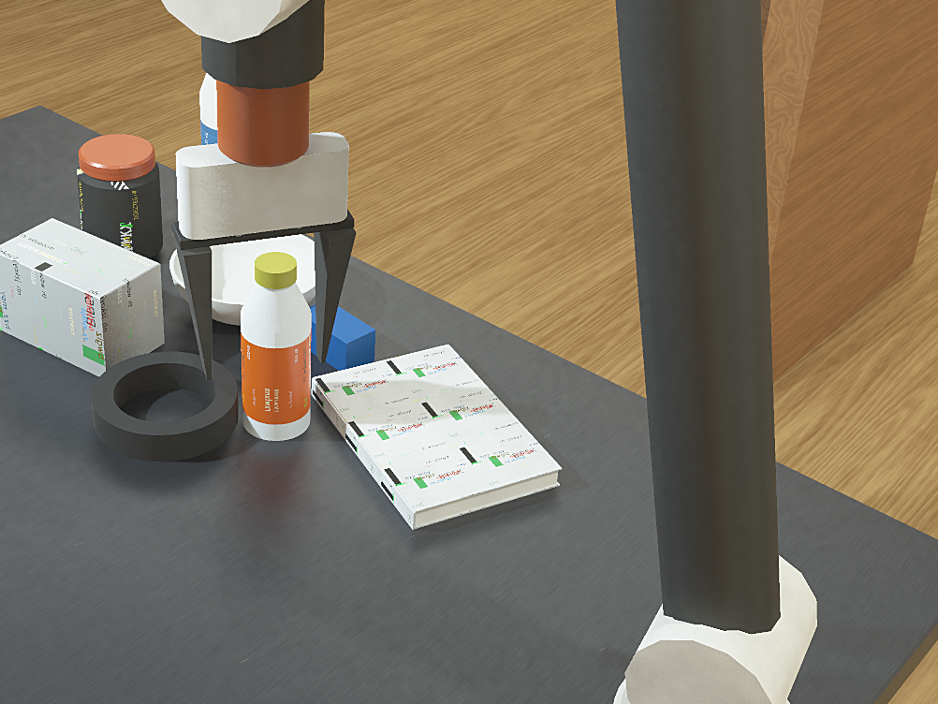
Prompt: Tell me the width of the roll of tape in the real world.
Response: 10.4 cm

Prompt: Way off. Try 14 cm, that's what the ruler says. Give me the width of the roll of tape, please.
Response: 14 cm

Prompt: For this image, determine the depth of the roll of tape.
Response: 145 cm

